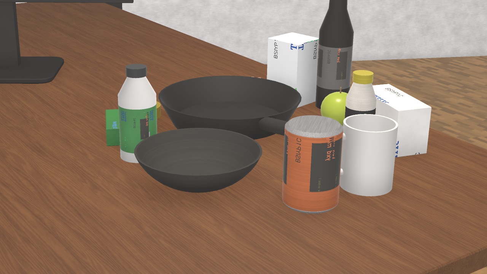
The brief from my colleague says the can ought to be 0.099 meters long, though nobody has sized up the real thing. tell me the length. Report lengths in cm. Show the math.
Depth ≈ 97.9 cm
Opposite edges: (310, 213), (314, 115)
Apparent size = √((314 - 310)² + (213 - 115)²) = 98 px
Focal length ≈ 760 px
Physical size = depth × apparent size / focal length = 97.9 × 98 / 760 = 12.6 cm
